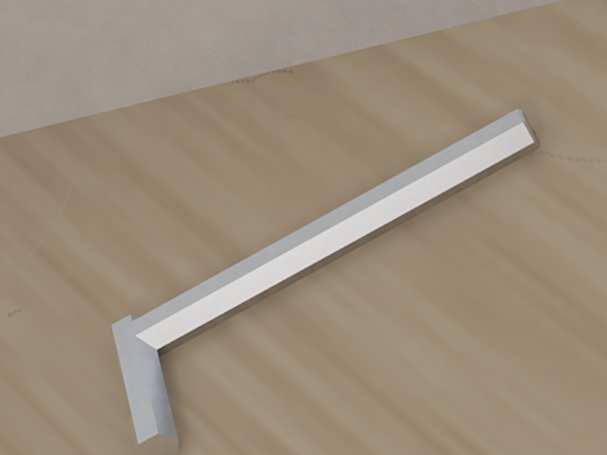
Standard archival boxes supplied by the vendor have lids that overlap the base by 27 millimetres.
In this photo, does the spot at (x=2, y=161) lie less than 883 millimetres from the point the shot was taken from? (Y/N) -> Y.
